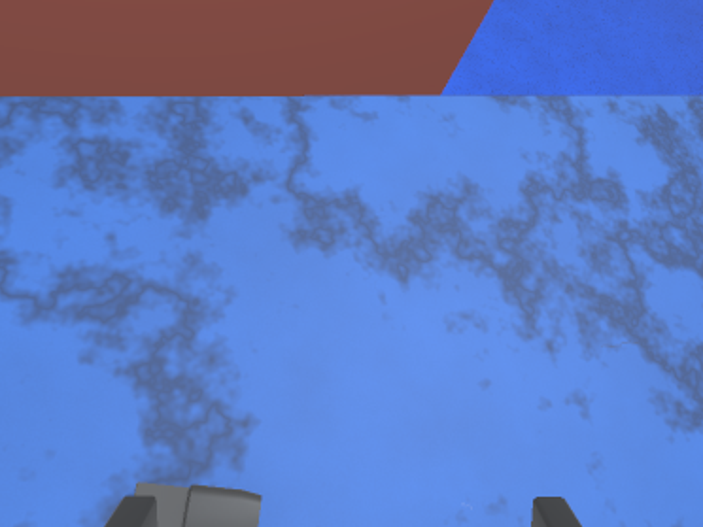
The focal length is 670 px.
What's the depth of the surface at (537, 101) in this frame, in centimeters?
32.2 centimetres
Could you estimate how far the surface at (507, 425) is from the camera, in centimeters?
24.7 centimetres
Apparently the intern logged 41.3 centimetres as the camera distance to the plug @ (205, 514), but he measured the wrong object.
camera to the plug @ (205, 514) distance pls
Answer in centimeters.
19.8 centimetres
